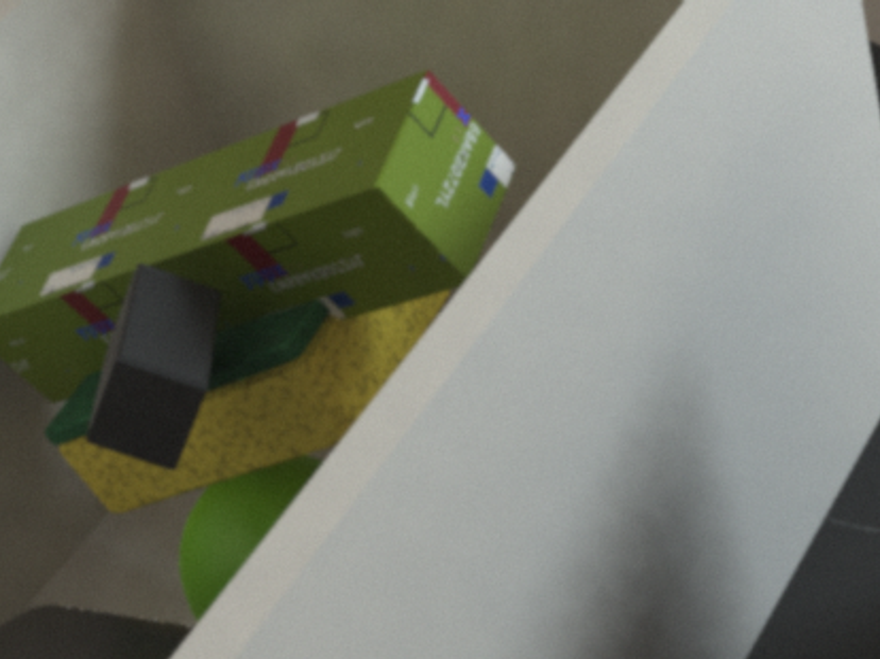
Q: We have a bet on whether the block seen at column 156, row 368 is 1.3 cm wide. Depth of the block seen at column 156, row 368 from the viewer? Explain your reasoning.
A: Real size ≈ 2.7 cm
Opposite edges: (109, 351), (207, 383)
Apparent size = √((207 - 109)² + (383 - 351)²) = 103 px
Focal length ≈ 2250 px
Distance from the camera = focal length × real size / apparent size = 2250 × 2.7 / 103 = 59.0 cm
